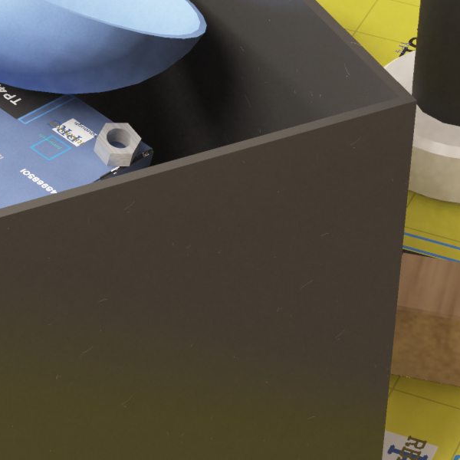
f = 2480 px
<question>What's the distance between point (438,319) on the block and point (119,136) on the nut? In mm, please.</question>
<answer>190 mm</answer>
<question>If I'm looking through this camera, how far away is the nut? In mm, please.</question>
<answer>1017 mm</answer>
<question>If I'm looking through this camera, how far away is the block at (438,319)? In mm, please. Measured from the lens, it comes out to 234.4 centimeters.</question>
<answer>2344 mm</answer>
